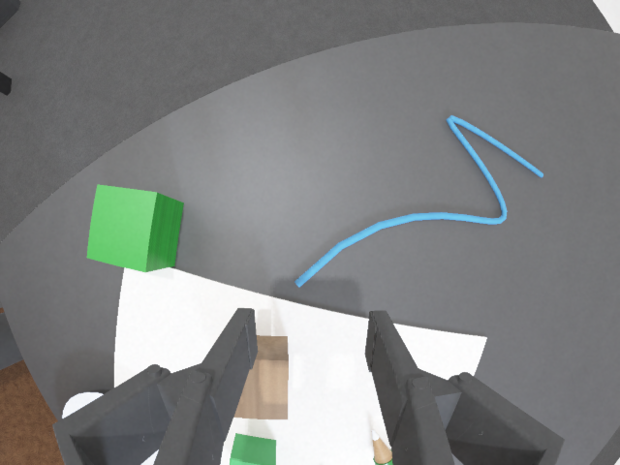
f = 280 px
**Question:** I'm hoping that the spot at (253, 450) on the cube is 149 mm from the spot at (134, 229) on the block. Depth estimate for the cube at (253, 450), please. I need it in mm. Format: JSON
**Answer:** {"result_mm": 153}

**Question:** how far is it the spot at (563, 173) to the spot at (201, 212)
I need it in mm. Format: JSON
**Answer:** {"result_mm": 344}

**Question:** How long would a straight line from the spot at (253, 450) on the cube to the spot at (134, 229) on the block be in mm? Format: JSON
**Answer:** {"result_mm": 166}

